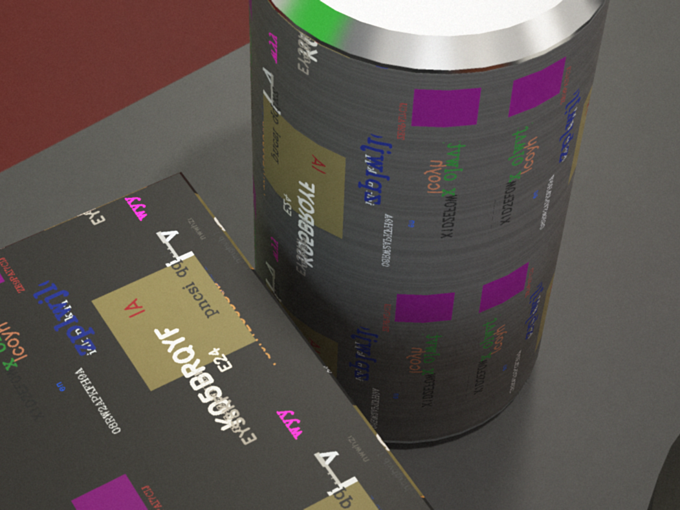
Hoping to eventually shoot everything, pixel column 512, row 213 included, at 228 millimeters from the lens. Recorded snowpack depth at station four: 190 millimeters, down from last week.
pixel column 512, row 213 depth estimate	310 millimeters
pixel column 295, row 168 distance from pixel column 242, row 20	1089 millimeters
